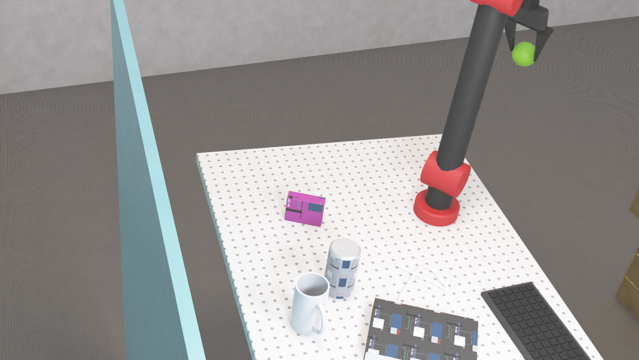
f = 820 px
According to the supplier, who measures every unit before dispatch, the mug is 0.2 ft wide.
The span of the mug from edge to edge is 0.2 ft.
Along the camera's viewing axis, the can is 4.9 ft out.
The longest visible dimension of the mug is 0.4 ft.
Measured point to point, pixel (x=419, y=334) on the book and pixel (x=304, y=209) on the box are 1.2 ft apart.
